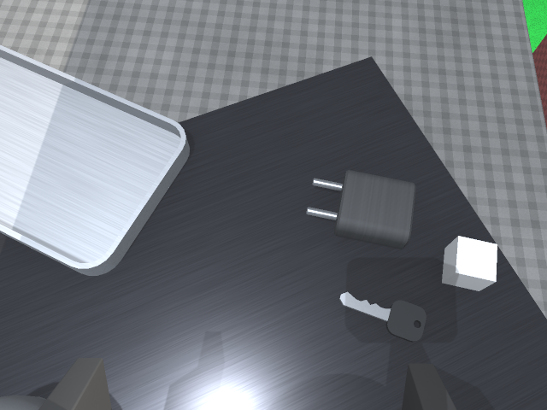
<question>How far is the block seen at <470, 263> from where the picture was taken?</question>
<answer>23.4 cm</answer>
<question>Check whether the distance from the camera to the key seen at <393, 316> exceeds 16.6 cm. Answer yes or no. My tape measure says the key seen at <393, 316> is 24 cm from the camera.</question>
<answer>yes</answer>
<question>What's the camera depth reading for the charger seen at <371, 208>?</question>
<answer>24.7 cm</answer>
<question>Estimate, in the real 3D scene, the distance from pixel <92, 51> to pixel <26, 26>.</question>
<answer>5.5 cm</answer>
